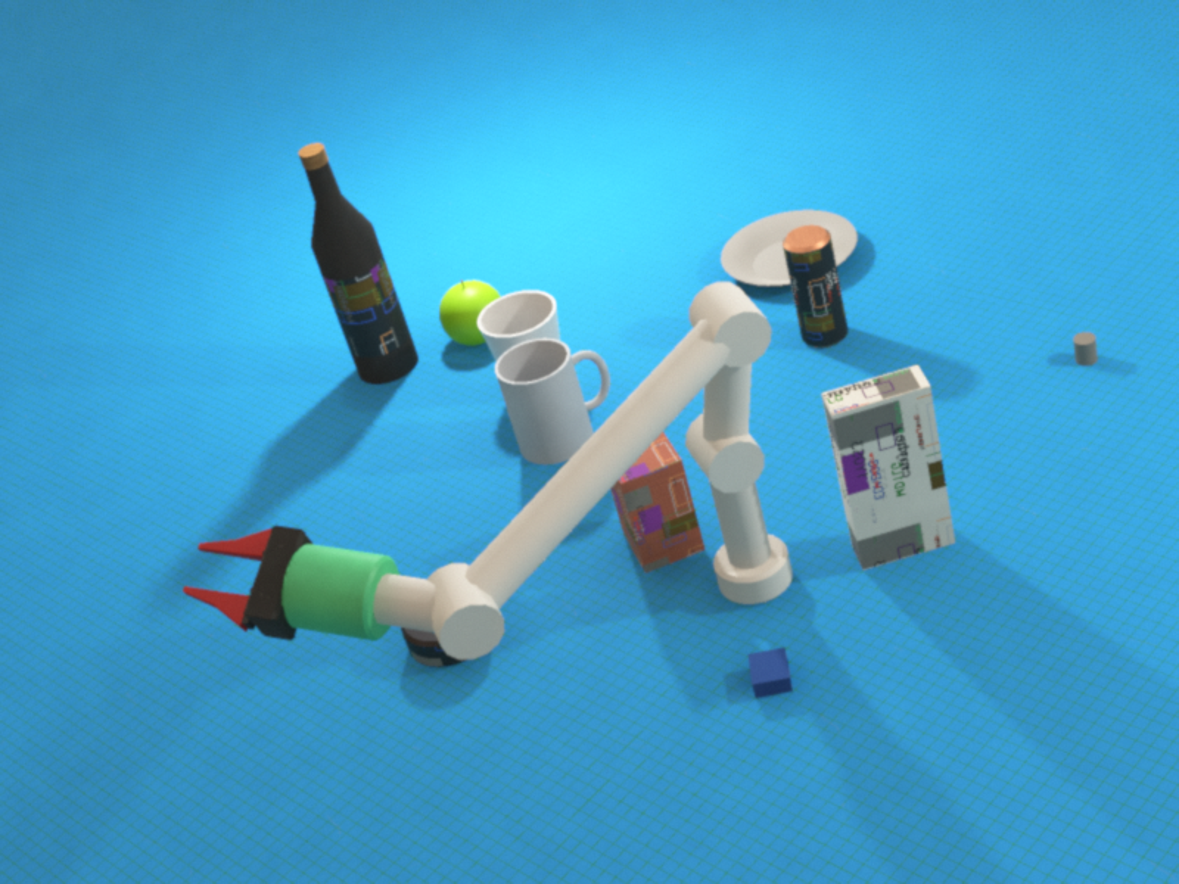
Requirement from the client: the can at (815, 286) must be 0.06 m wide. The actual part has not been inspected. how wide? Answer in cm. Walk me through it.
Distance ≈ 211.5 cm
Edges: (791, 291), (839, 281)
Size in pixels = √((839 − 791)² + (291 − 281)²) = 49 px
Focal length ≈ 1930 px
Physical size = distance × size in pixels ÷ focal length = 211.5 × 49 ÷ 1930 = 5.4 cm
